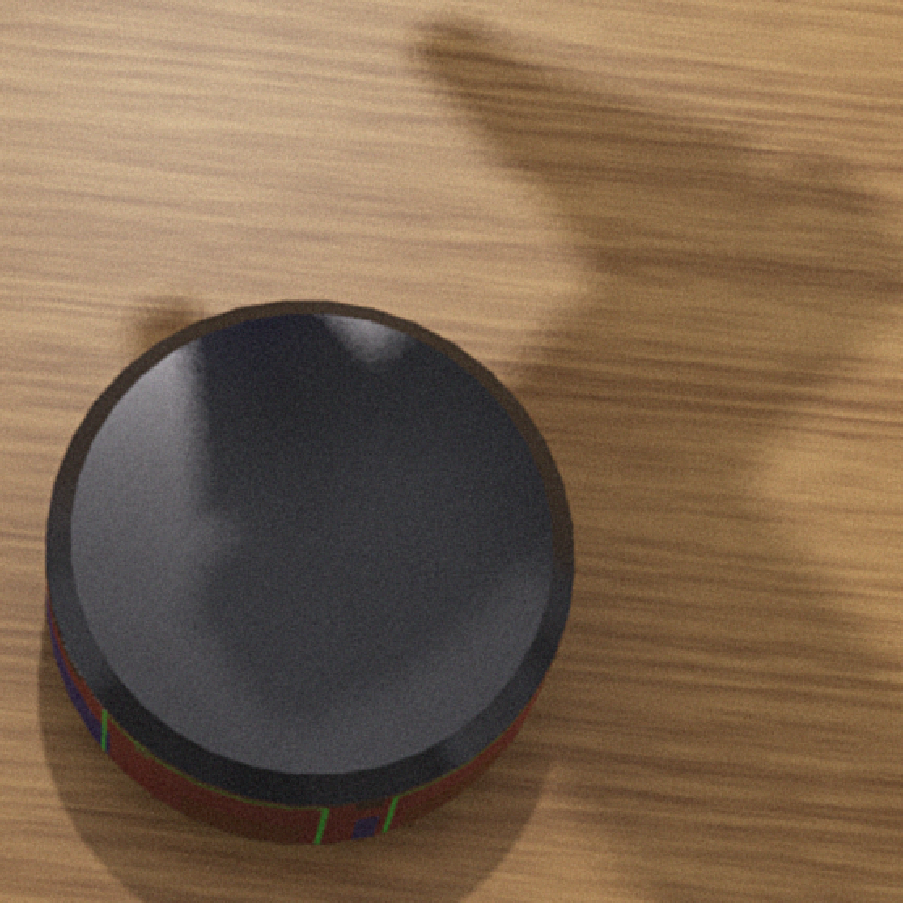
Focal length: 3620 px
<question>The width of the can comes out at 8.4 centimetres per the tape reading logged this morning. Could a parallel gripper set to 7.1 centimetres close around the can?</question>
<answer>No.</answer>
